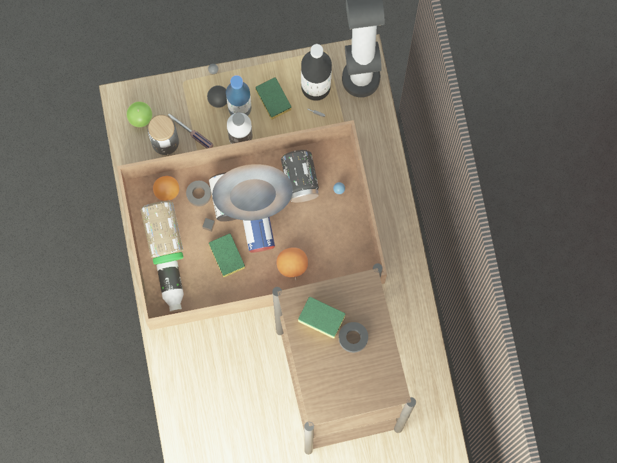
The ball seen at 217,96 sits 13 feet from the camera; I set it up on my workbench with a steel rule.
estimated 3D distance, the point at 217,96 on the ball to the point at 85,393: 3 feet
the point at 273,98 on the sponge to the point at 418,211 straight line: 3 feet
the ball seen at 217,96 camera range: 13 feet
